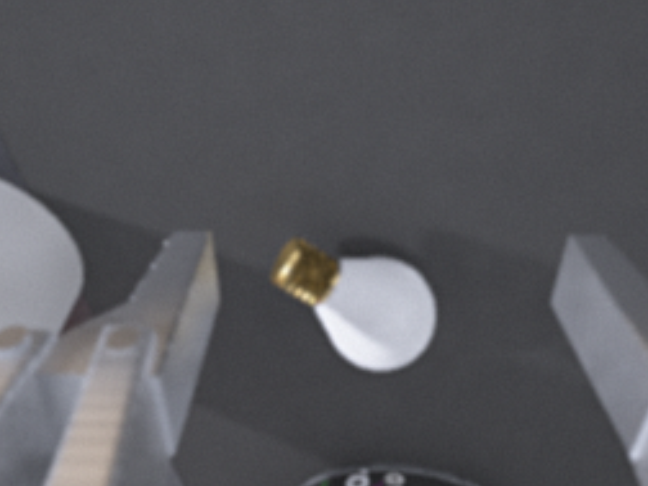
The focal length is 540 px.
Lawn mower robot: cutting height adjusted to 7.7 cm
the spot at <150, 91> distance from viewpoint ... 11 cm
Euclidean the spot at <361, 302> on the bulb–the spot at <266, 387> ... 7 cm
